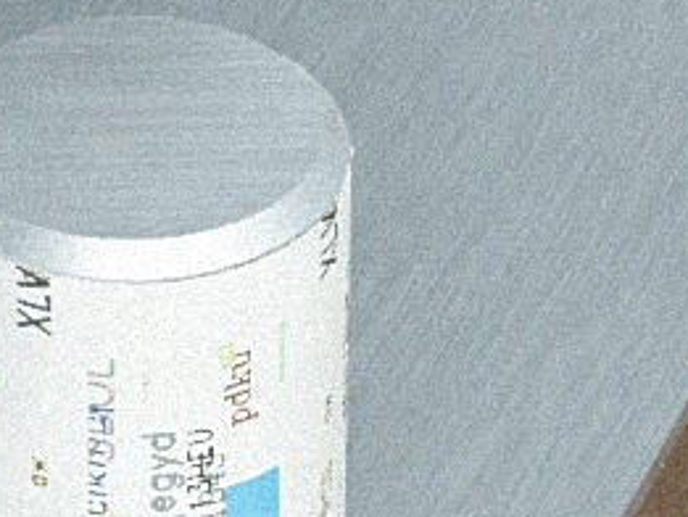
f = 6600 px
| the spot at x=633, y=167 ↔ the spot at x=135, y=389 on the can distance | 22.9cm |
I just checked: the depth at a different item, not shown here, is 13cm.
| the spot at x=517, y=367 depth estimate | 115cm |
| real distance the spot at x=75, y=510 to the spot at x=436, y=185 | 20.4cm |
